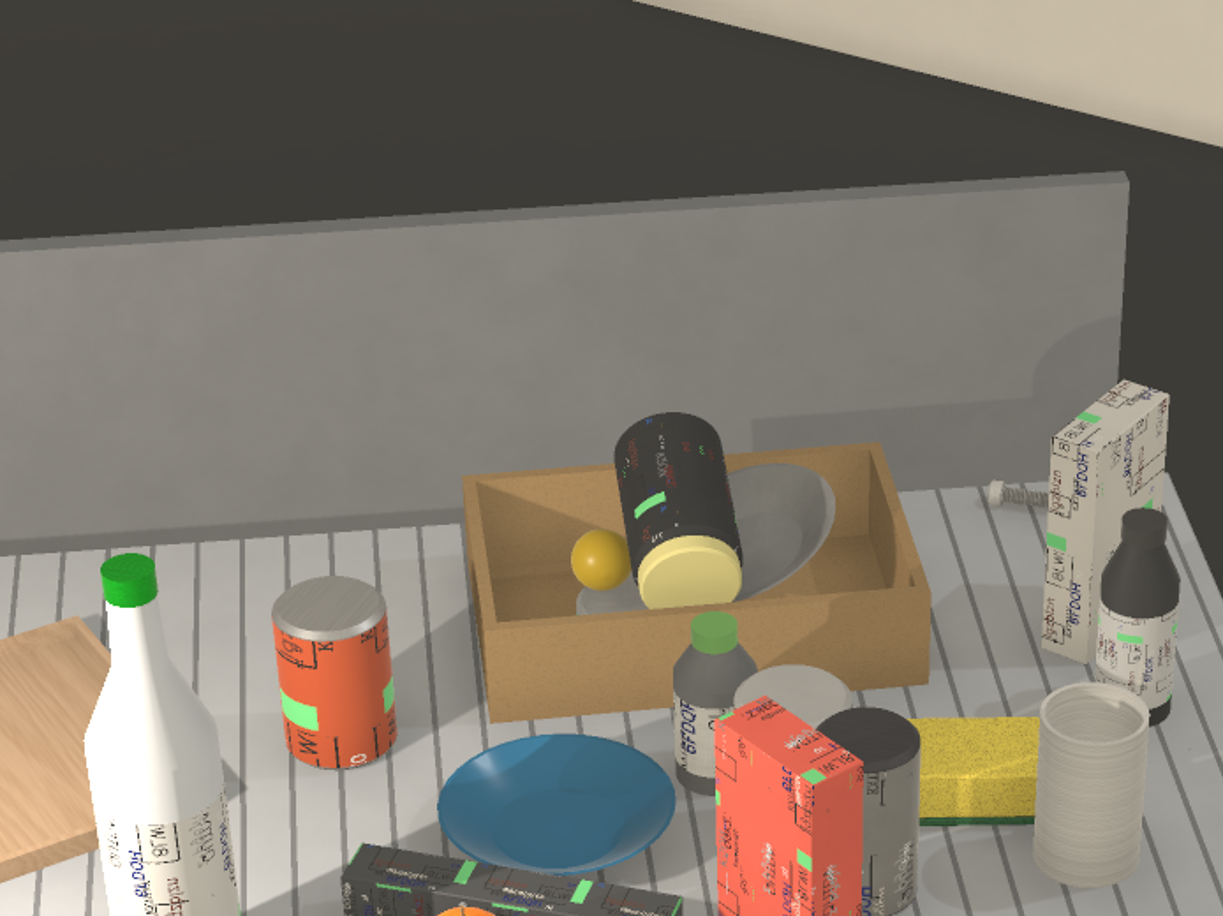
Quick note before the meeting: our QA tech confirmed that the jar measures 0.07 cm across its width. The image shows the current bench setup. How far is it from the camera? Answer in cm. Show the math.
0.07 cm can't be right, so I'll go by the picture.
Physical size ≈ 7.2 cm
Endpoints: (625, 518), (731, 501)
Size in the image = √((731 - 625)² + (518 - 501)²) = 107 px
Focal length ≈ 3410 px
Depth = focal length · physical size / size in the image = 3410 · 7.2 / 107 = 229.5 cm
